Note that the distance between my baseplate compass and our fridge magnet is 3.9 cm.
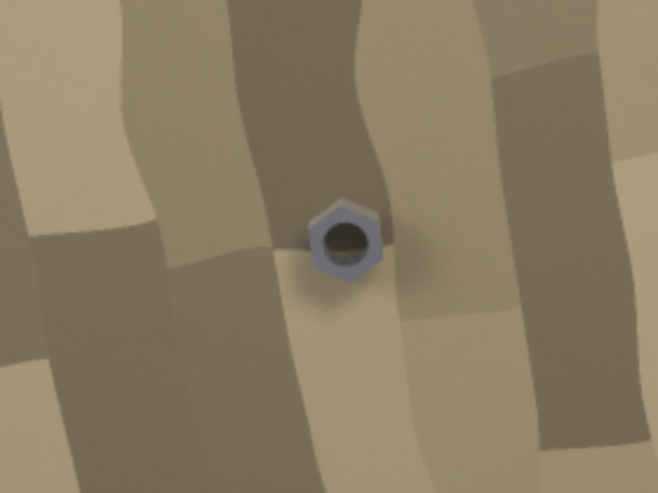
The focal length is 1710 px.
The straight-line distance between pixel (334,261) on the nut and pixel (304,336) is 1.8 cm.
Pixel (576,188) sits 31.6 cm from the camera.
